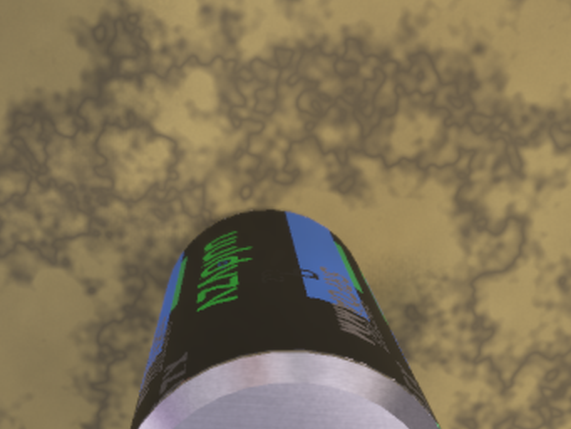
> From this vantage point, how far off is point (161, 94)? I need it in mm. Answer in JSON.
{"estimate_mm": 243}
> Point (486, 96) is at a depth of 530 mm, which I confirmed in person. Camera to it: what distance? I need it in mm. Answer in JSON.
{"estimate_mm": 530}
